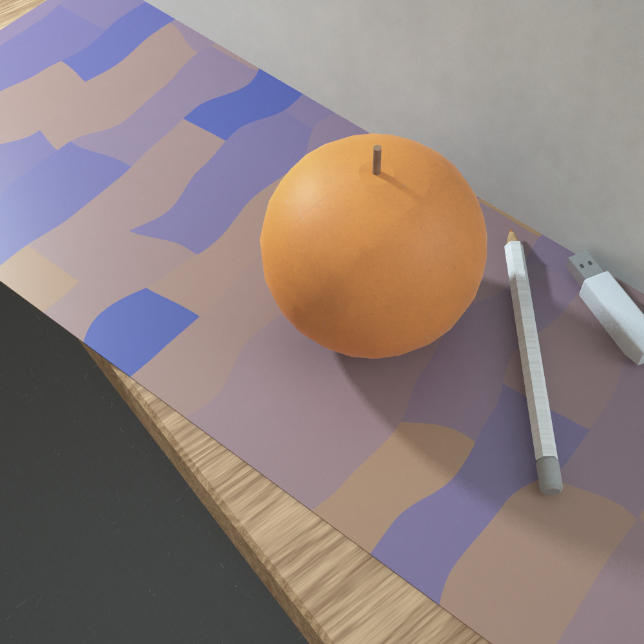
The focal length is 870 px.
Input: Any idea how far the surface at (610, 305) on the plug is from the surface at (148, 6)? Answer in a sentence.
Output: I'd say 27.1 cm.
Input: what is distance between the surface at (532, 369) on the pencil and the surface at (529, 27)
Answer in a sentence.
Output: They're about 11.3 cm apart.
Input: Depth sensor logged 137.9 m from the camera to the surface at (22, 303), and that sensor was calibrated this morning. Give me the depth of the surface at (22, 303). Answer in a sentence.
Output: It looks closer to 137.9 cm, so I'd double-check that 137.9 m.
